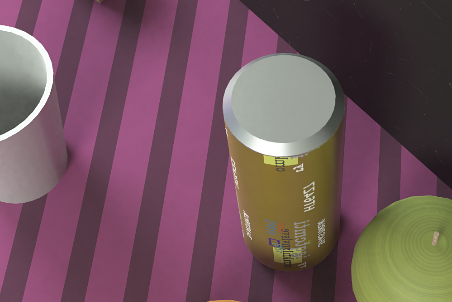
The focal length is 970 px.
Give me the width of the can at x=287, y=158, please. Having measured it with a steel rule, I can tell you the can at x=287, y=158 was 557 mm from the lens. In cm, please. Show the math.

Depth ≈ 55.7 cm (your figure)
Edge pixels: (231, 162), (342, 162)
Apparent size = 342 - 231 = 111 px
Real size = depth × apparent size / focal length = 55.7 × 111 / 970 = 6.4 cm
